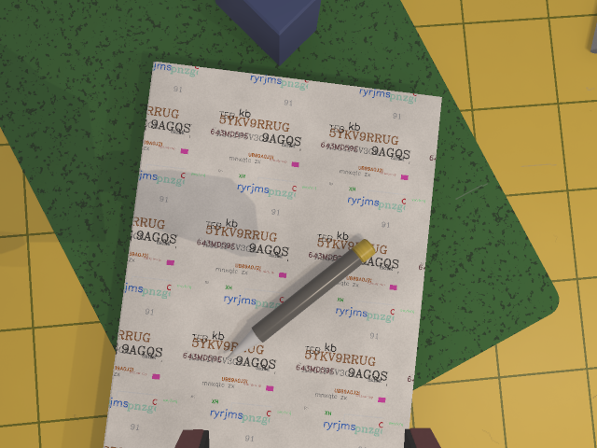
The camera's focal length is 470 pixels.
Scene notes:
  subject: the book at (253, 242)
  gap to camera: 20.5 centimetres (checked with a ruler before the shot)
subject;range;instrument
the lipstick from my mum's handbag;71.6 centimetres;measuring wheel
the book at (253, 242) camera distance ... 20.5 centimetres
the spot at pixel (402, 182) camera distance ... 20.9 centimetres
